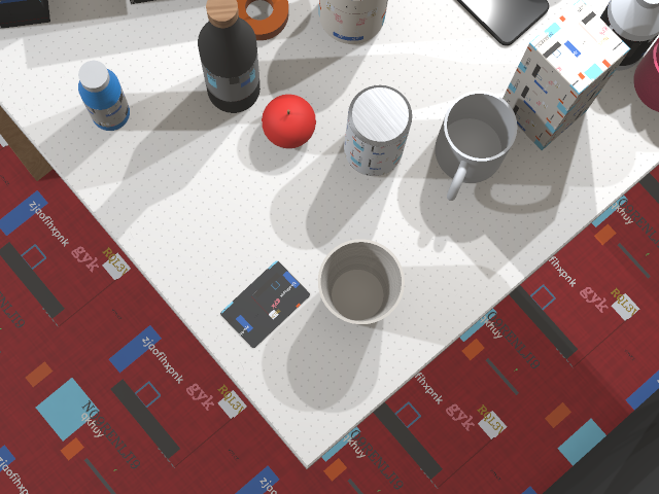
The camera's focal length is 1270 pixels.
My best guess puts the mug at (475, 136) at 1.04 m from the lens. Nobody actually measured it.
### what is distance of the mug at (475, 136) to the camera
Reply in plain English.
1.42 m.

